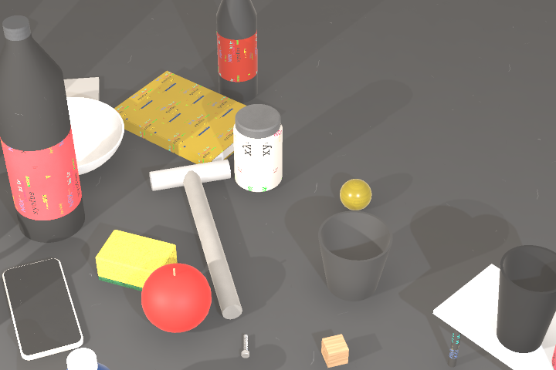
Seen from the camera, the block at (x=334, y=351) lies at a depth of 1.21 m.
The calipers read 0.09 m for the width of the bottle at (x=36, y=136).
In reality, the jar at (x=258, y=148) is 0.07 m wide.
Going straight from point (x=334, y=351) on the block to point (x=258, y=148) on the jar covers 0.33 m.
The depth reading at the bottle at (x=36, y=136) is 1.34 m.
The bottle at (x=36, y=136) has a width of 0.09 m.
